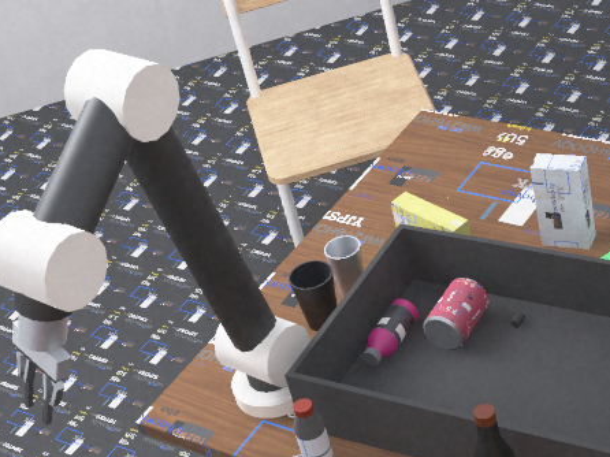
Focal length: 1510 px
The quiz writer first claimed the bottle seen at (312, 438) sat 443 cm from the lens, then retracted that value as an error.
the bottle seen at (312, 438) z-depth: 233 cm
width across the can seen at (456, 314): 7 cm
